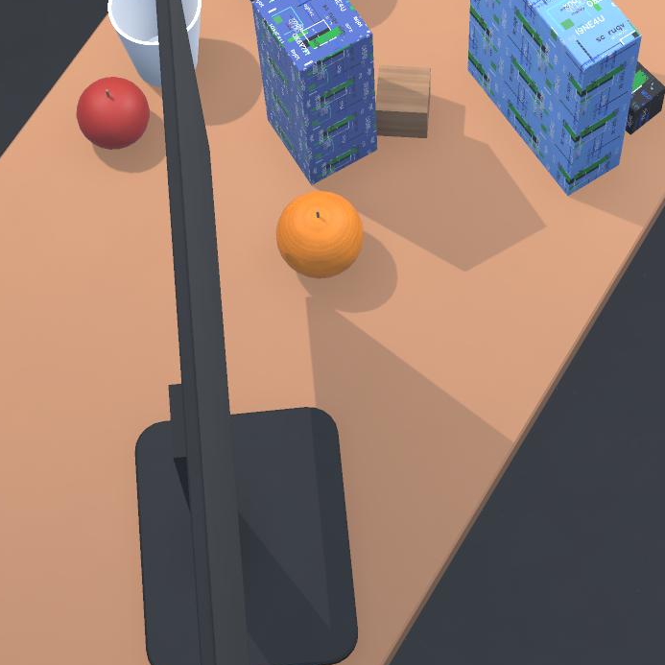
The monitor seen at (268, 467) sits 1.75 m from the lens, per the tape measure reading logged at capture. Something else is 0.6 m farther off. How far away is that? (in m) 2.35 m
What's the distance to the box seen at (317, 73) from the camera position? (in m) 1.7 m
